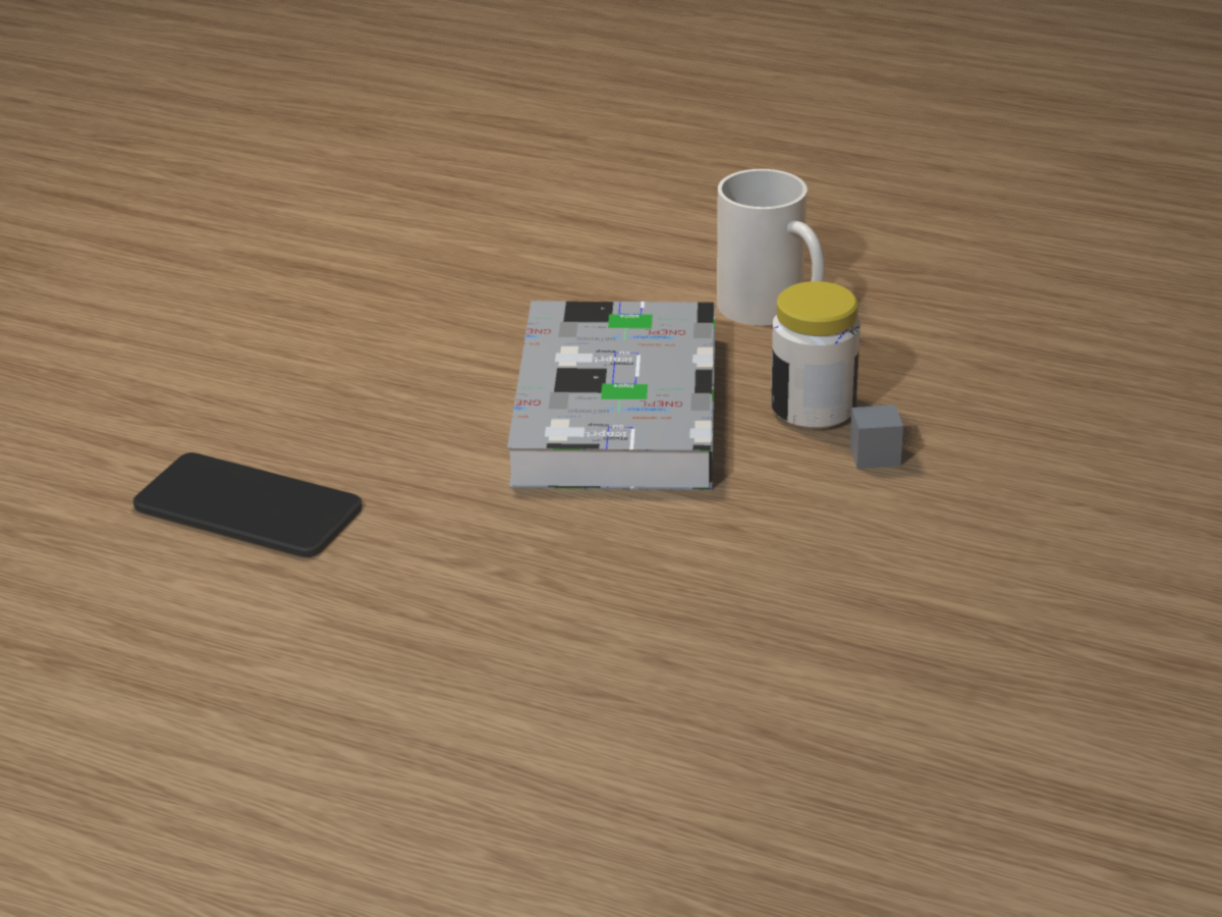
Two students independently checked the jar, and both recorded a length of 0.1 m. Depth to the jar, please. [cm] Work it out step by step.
Actual span = 10.0 cm, as given
Opposite edges: (812, 429), (818, 281)
Span in the image = √((818 − 812)² + (429 − 281)²) = 148 px
Focal length ≈ 2180 px
Distance from the camera = focal length × actual span ÷ span in the image = 2180 × 10.0 ÷ 148 = 147.3 cm
